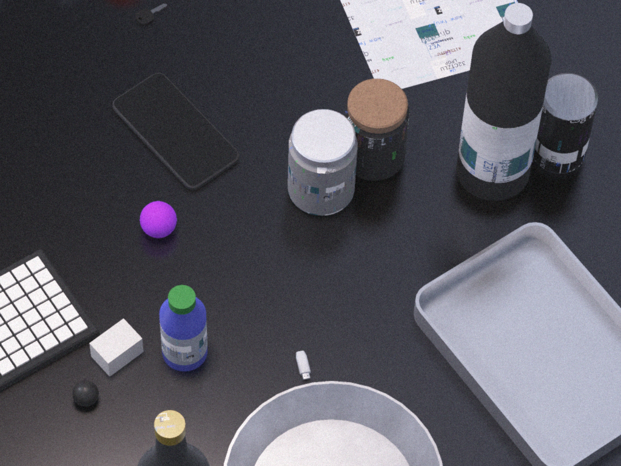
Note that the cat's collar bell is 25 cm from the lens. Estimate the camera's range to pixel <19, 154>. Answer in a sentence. In camera coordinates, pixel <19, 154> has a depth of 274 cm.
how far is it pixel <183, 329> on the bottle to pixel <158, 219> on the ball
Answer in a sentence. A string stretched from pixel <183, 329> on the bottle to pixel <158, 219> on the ball would measure 18 cm.
